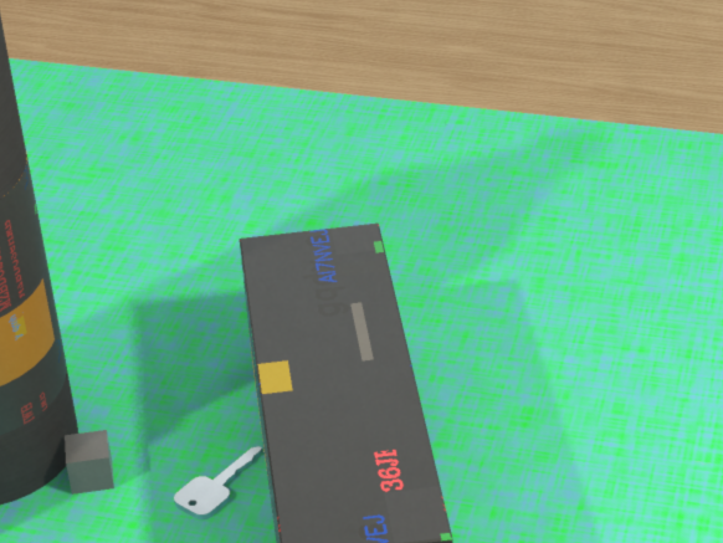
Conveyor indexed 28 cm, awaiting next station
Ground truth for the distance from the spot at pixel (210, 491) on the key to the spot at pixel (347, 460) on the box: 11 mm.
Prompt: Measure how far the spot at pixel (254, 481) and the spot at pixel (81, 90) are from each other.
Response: Around 36.6 cm

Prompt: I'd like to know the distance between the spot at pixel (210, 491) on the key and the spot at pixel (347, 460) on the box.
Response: Roughly 11.4 cm. The 11 mm figure must have the wrong number or unit.

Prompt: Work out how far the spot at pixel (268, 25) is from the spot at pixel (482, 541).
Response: Around 173.7 cm

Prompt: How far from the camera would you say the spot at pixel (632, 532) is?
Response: Around 82.5 cm

